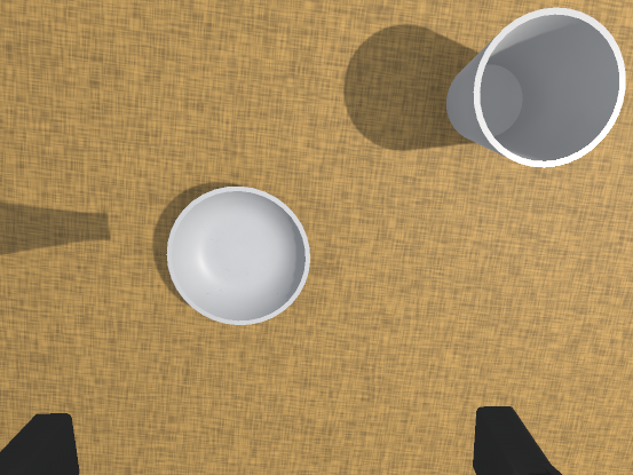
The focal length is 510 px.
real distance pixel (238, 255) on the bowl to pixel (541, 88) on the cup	8.5in.
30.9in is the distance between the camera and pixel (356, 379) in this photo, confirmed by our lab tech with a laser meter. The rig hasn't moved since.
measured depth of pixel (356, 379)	30.9in.
